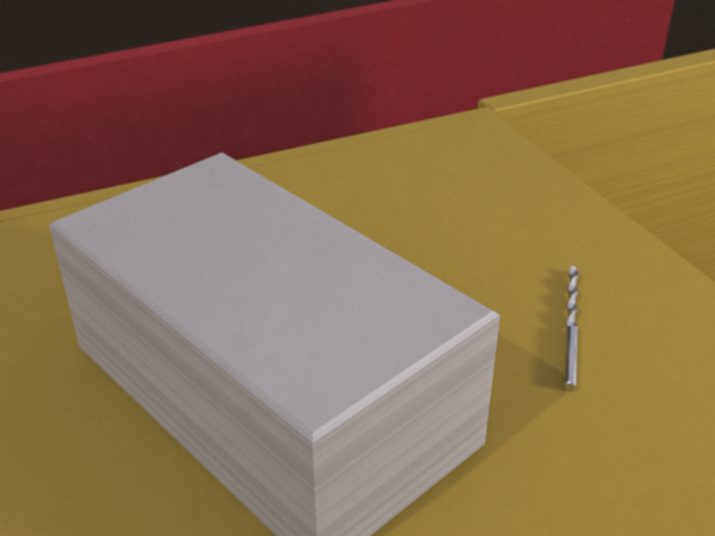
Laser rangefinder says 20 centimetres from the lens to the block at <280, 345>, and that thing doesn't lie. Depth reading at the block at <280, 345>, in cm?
20
